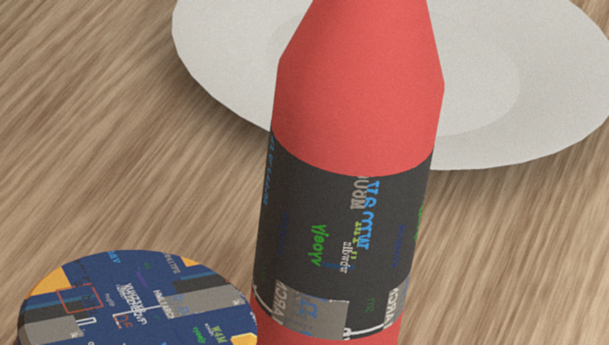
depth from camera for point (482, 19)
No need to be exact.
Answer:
91 cm.
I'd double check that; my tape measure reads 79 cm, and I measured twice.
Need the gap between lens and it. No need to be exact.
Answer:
79 cm.
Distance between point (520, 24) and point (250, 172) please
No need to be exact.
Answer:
18 cm.
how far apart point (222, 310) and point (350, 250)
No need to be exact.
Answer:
9 cm.
